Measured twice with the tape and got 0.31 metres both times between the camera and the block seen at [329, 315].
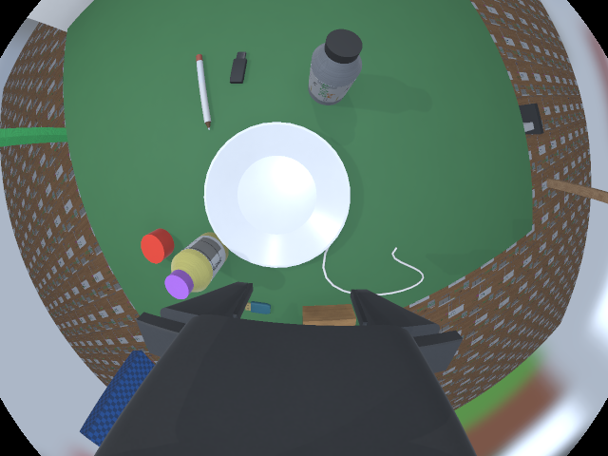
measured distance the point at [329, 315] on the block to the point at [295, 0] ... 0.495 metres
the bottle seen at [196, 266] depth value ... 0.219 metres
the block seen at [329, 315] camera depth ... 0.31 metres
